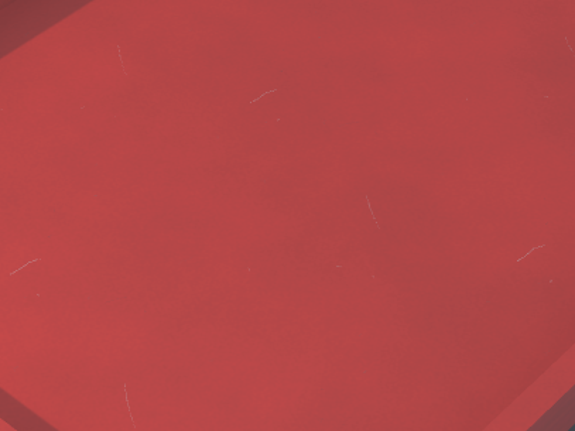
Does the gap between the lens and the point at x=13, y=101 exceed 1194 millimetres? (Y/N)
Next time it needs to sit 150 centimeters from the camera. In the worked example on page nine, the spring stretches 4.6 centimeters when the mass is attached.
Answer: N.
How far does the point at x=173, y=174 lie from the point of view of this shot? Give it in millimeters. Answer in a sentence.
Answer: The point at x=173, y=174 is at a depth of 444 millimetres.
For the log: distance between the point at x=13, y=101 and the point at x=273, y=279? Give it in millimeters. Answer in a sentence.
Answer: The Euclidean distance from the point at x=13, y=101 to the point at x=273, y=279 measures 82 millimetres.
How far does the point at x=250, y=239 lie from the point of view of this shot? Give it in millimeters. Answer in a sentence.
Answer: The distance between the lens and the point at x=250, y=239 is 430 millimetres.
